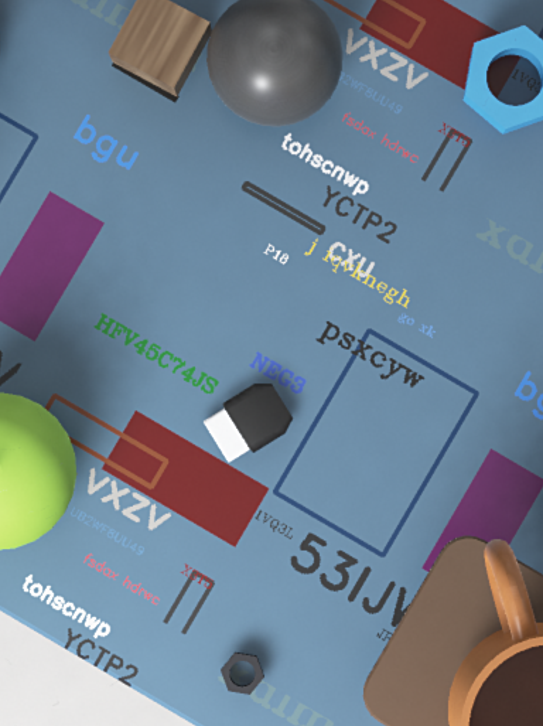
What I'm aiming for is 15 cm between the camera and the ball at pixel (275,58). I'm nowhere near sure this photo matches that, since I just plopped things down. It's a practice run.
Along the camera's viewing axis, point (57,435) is 131 cm out.
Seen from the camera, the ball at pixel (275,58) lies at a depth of 130 cm.
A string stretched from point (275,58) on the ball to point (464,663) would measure 26 cm.
